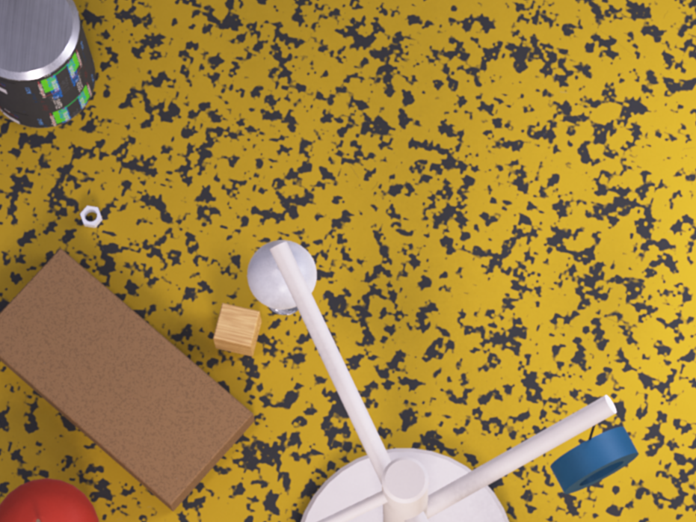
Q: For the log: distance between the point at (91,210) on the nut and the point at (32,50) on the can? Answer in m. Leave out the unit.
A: 0.14
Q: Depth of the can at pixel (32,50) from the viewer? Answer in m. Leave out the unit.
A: 1.88
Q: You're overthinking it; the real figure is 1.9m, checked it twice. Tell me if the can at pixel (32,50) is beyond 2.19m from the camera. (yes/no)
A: no
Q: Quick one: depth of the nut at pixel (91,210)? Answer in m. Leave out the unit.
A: 1.98
